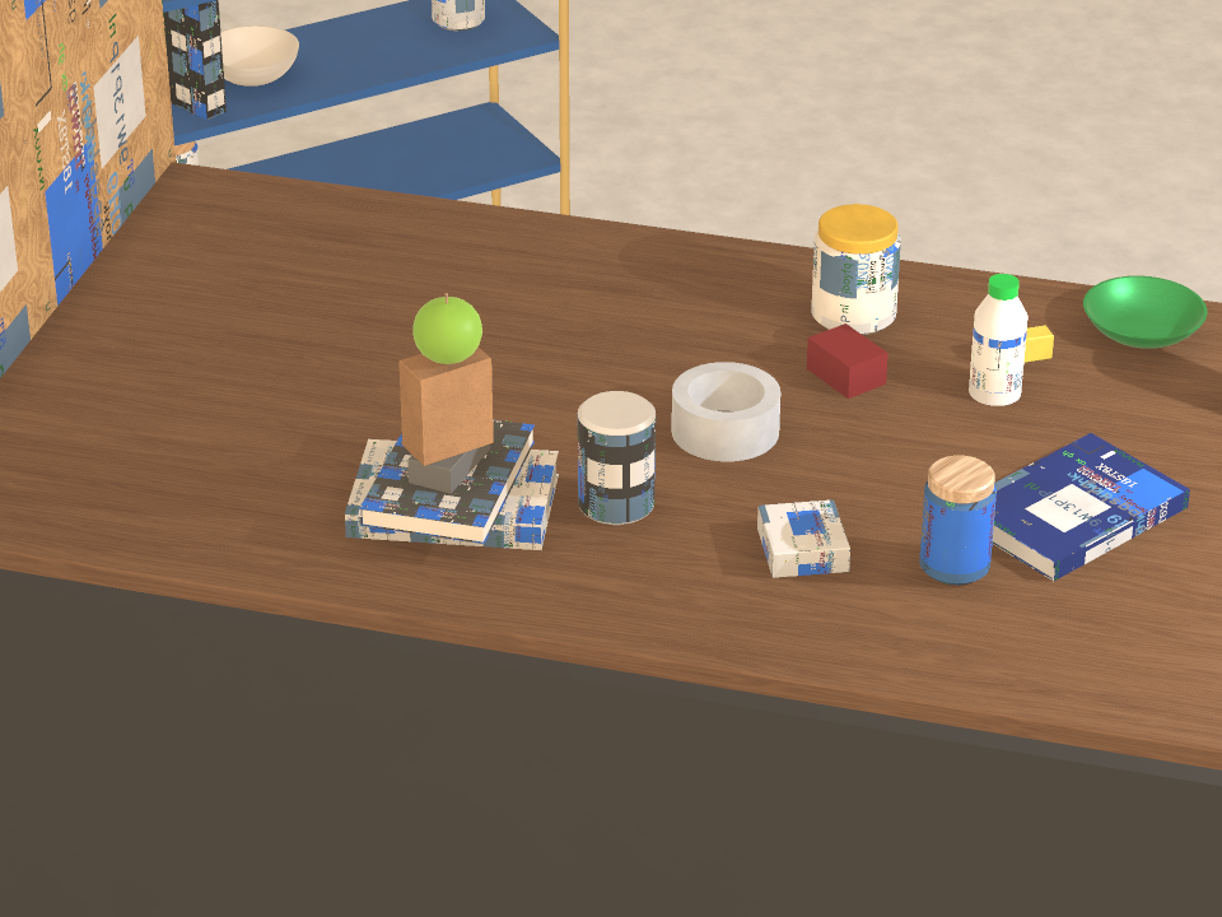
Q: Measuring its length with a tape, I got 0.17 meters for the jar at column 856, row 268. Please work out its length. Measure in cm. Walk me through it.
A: True size ≈ 17.0 cm (from the question)
So the length is 17.0 cm.
